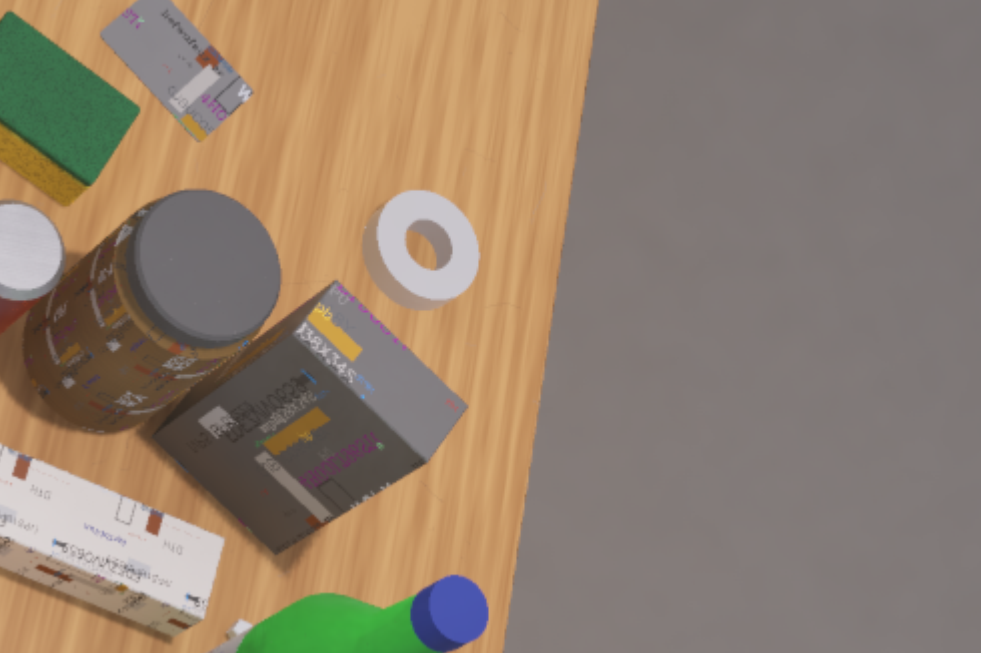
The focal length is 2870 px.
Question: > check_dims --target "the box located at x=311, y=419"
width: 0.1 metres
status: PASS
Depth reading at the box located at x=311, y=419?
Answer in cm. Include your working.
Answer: Real span ≈ 10.0 cm, as given
Edge pixels: (237, 352), (380, 489)
Span in pixels = √((380 - 237)² + (489 - 352)²) = 198 px
Distance = focal length · real span / span in pixels = 2870 · 10.0 / 198 = 144.9 cm
